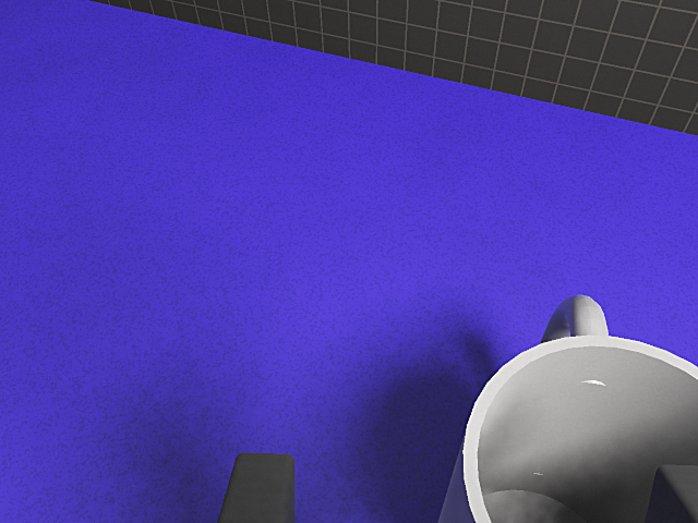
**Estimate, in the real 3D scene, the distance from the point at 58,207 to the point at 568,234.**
26 cm.

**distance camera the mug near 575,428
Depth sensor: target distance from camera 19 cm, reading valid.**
19 cm.

